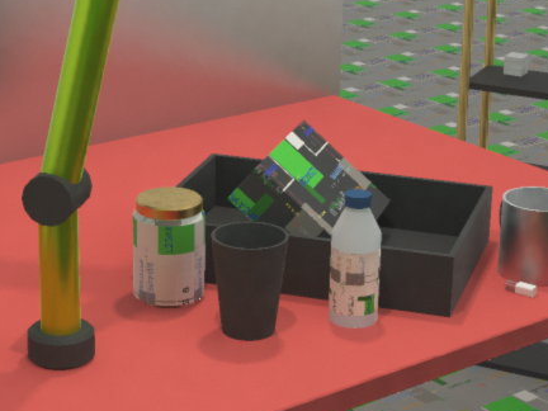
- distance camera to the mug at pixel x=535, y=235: 6 feet
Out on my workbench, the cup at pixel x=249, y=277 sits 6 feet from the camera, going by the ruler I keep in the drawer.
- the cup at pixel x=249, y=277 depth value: 6 feet
